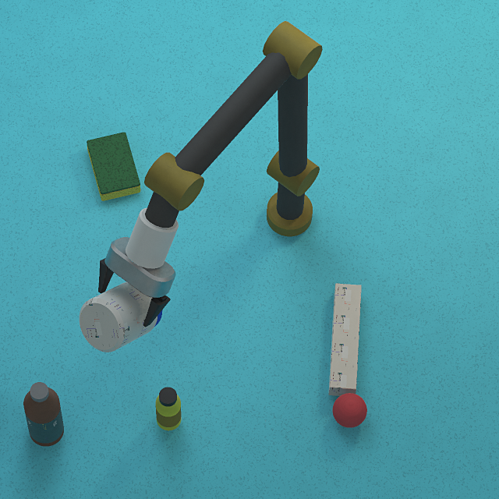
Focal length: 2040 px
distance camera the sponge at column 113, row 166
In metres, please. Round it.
3.7 m
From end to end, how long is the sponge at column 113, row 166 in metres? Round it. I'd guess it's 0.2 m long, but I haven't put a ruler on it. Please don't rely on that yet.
0.1 m
